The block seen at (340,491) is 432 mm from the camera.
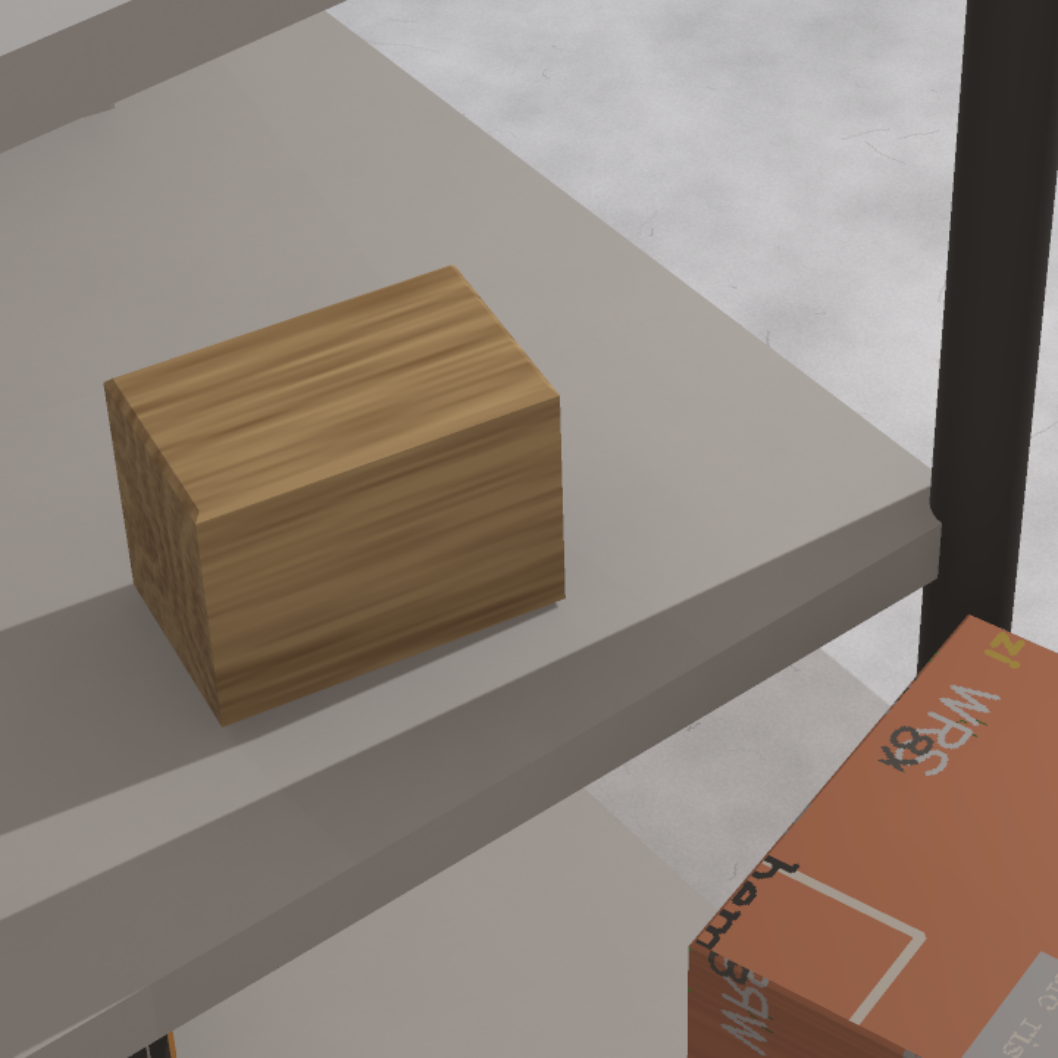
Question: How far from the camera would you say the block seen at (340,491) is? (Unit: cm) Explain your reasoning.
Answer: Depth = 43.2 cm, as given
So the depth is 43.2 cm.
